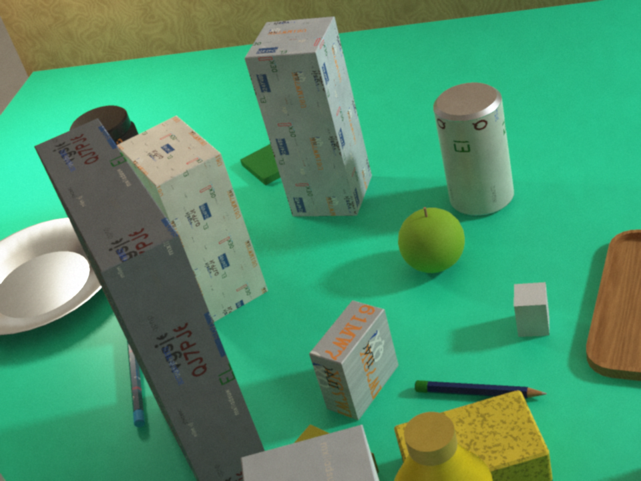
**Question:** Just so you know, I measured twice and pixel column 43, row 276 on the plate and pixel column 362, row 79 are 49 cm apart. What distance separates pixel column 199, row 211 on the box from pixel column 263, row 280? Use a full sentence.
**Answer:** From pixel column 199, row 211 on the box to pixel column 263, row 280 it is 11.8 cm.

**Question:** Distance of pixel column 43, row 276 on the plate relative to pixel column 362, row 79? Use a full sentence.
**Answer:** A straight line from pixel column 43, row 276 on the plate to pixel column 362, row 79 would be 49 cm long.

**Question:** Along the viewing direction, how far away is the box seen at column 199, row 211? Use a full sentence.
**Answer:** The range from the camera to the box seen at column 199, row 211 is 93.2 cm.

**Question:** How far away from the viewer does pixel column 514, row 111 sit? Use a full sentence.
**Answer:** The depth at pixel column 514, row 111 is 117.7 cm.

